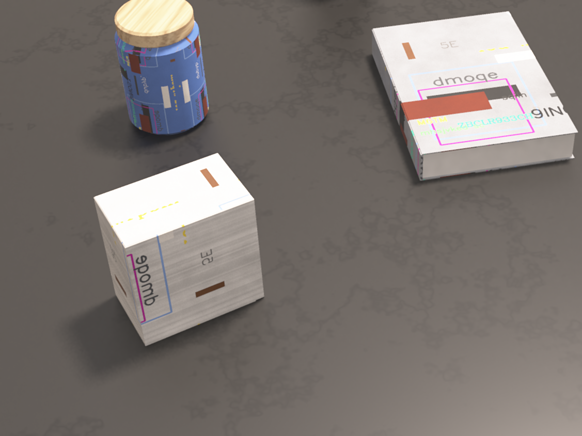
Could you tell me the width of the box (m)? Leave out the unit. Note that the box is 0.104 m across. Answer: 0.104
